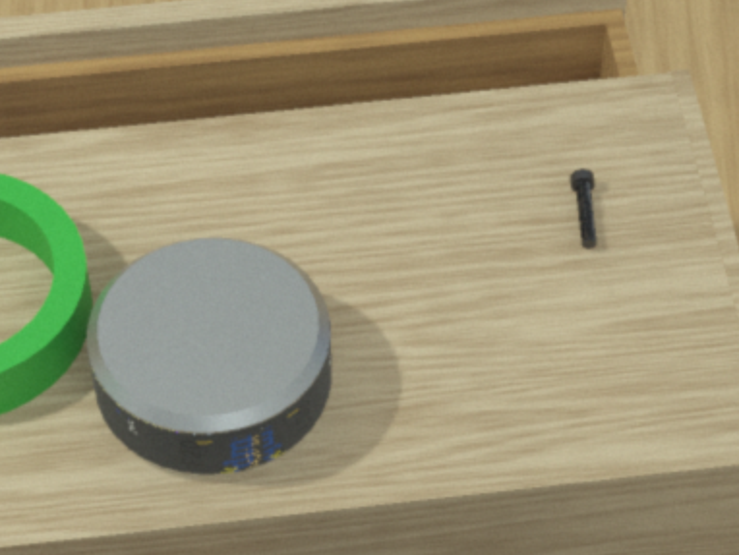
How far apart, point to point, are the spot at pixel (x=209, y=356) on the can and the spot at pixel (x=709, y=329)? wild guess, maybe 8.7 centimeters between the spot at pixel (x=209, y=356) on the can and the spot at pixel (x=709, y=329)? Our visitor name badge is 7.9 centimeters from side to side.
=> I get 18.6 centimeters.
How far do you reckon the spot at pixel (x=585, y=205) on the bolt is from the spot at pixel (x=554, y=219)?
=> My estimate is 1.3 centimeters.
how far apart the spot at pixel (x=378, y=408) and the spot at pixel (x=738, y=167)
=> It comes to 41.8 centimeters.
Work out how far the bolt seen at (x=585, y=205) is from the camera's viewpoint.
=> I'd say 89 centimeters.
